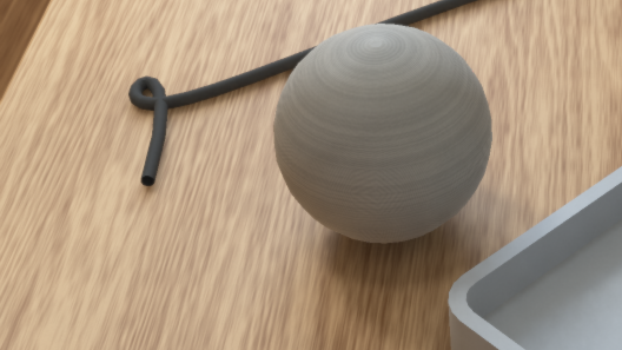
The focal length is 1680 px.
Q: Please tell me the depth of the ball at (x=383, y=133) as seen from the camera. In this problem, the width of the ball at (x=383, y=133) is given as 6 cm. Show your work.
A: Actual span = 6.0 cm (from the question)
Edge pixels: (305, 210), (460, 56)
Span in the image = √((460 − 305)² + (210 − 56)²) = 218 px
Depth = focal length × actual span ÷ span in the image = 1680 × 6.0 ÷ 218 = 46.2 cm
